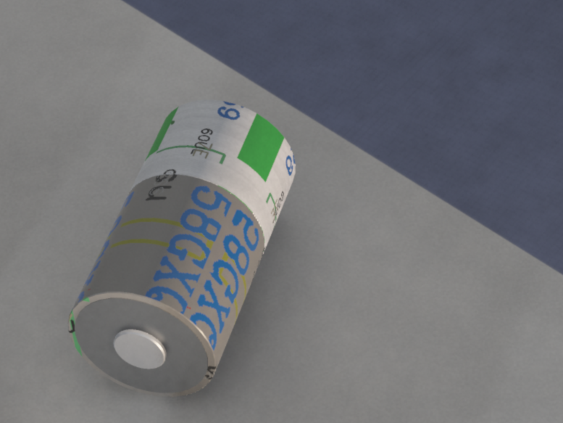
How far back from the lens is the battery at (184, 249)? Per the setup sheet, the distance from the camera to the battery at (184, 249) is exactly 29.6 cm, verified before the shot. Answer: 29.6 cm
